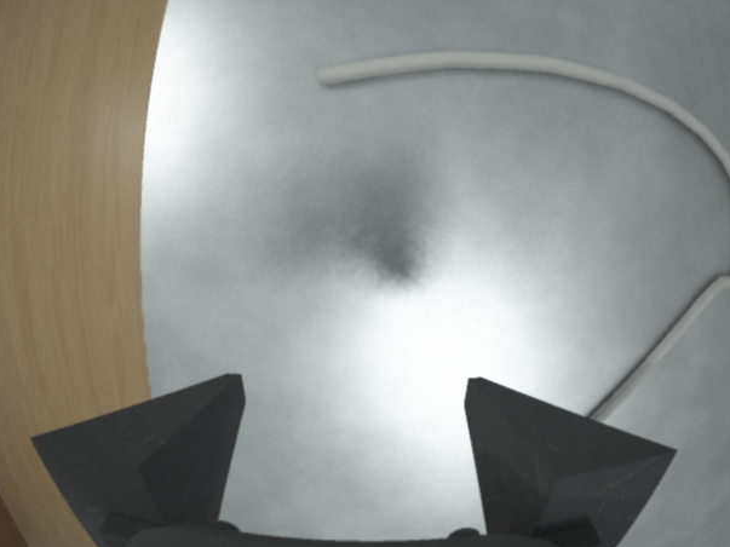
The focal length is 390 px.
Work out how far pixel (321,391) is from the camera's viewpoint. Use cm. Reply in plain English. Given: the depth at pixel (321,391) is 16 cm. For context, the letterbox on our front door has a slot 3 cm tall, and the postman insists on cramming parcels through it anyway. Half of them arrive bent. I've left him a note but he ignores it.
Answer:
No need to estimate: it's 16 cm.
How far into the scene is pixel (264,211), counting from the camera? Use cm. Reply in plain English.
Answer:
14.3 cm from the camera.
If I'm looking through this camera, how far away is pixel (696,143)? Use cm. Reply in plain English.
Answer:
Depth: 13.9 cm.
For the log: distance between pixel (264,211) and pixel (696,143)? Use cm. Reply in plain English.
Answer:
It comes to 21.2 cm.
